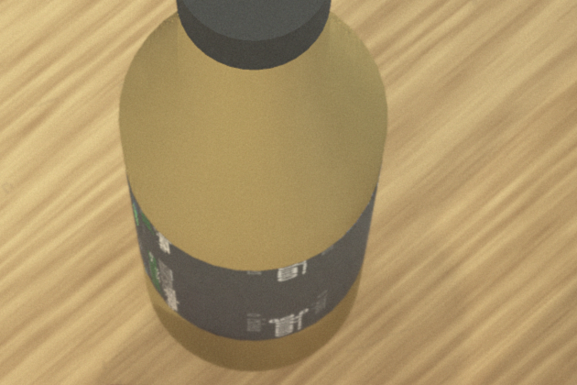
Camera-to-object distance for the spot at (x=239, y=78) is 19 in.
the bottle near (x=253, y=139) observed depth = 20 in
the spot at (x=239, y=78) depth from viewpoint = 19 in
